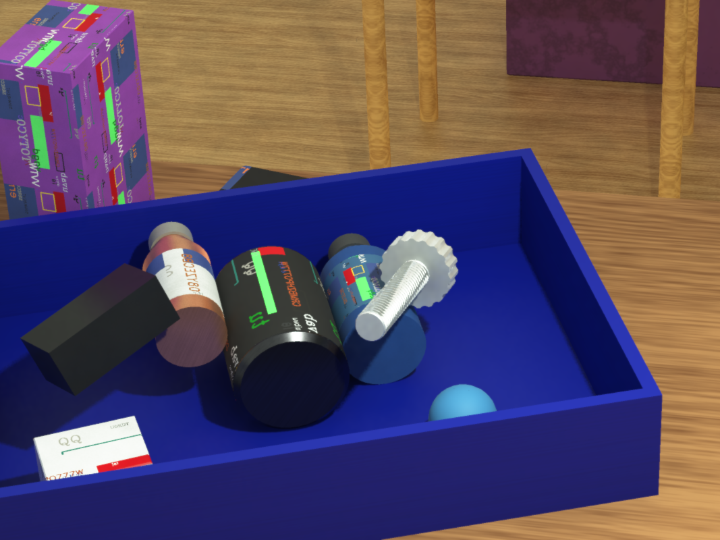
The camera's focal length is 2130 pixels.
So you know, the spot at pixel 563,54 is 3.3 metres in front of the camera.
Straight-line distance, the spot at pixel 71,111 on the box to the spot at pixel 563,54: 1.9 metres.
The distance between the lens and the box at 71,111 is 1.4 metres.
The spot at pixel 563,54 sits 3.3 metres from the camera.
